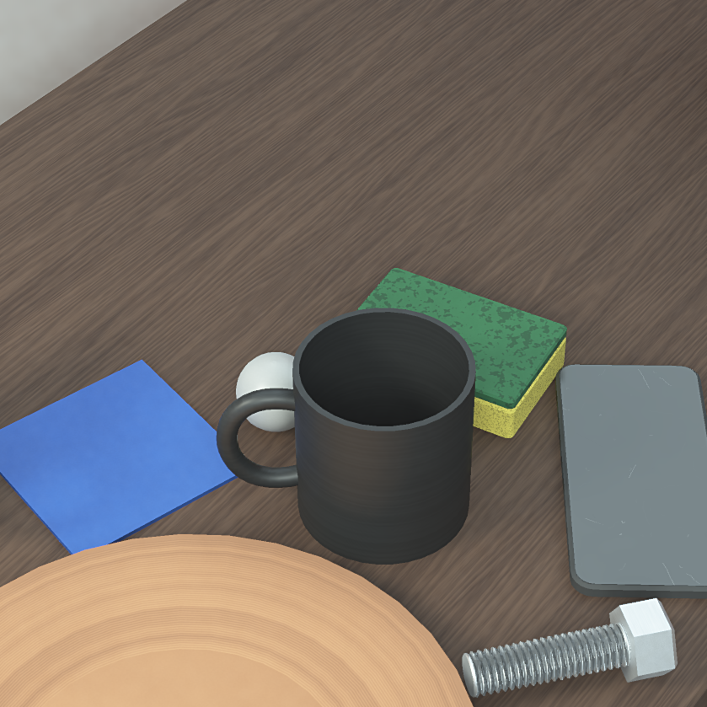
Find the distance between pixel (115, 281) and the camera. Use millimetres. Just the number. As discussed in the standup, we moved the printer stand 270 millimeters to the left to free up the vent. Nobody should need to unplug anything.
1018
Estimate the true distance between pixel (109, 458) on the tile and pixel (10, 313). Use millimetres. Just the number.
132
